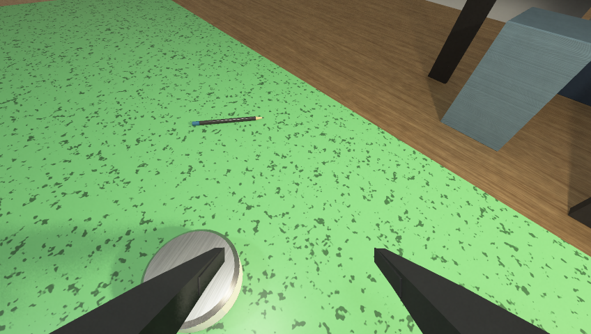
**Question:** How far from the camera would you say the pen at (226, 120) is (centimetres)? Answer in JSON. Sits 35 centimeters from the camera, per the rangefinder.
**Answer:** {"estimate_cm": 35}

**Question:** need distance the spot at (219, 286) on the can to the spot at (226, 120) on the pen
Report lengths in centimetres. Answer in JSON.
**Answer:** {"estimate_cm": 24.1}

